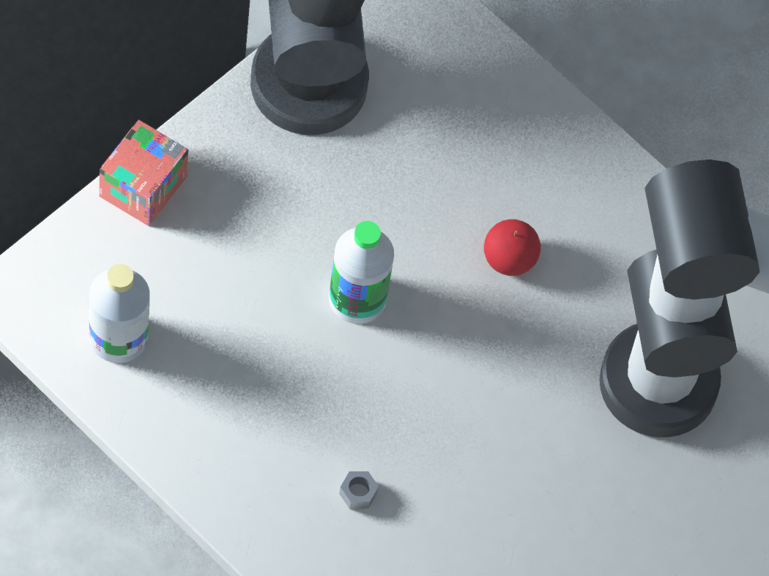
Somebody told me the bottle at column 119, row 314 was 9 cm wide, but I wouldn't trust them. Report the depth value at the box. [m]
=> Roughly 4.54 metres
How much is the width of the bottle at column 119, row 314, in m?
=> Roughly 0.07 metres
